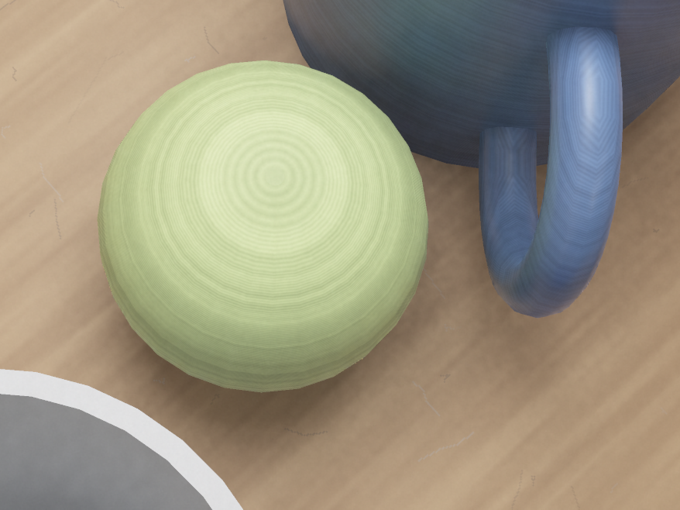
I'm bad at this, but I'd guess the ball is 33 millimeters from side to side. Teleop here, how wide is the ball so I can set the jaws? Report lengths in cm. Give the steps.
Distance ≈ 20.4 cm
Opposite edges: (146, 109), (379, 342)
Size in pixels = √((379 - 146)² + (342 - 109)²) = 330 px
Focal length ≈ 1290 px
Physical size = distance · size in pixels / focal length = 20.4 · 330 / 1290 = 5.2 cm
